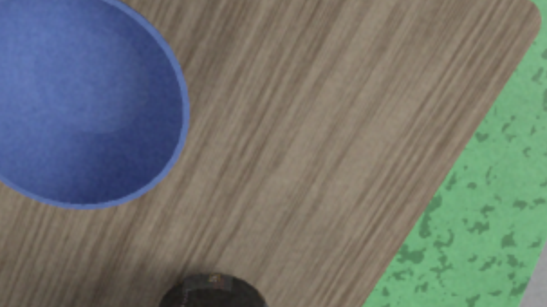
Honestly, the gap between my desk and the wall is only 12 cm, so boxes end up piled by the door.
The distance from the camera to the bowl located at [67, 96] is 37 cm.
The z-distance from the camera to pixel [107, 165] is 37 cm.
